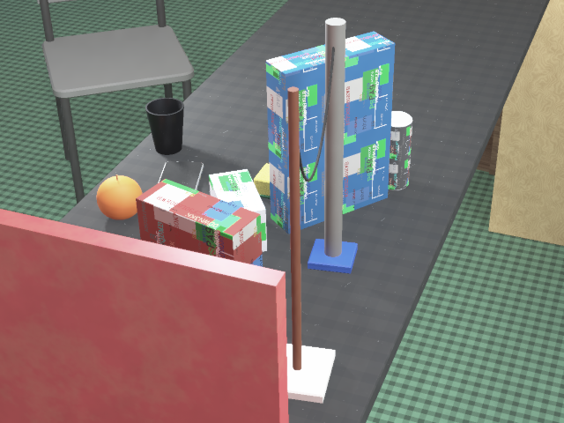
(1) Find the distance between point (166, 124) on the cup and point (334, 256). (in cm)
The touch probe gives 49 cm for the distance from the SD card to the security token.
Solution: around 45.2 cm
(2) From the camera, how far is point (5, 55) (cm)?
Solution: around 428 cm
